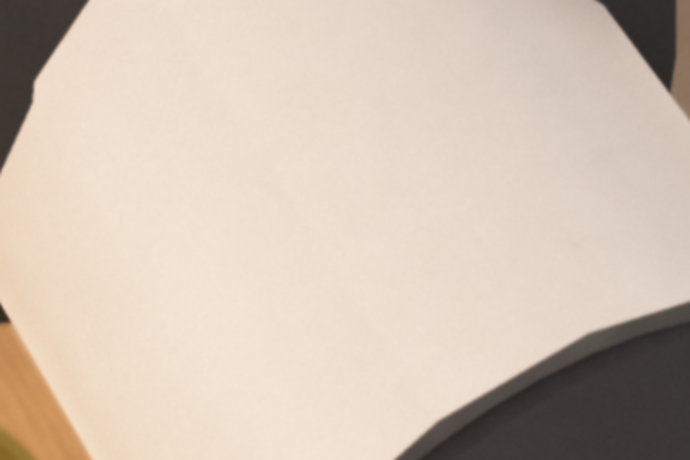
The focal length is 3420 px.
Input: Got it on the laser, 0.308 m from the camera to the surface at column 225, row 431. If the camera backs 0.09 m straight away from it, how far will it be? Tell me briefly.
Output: It works out to 0.398 m.
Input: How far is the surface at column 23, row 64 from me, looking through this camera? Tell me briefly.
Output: It's 0.325 m away.
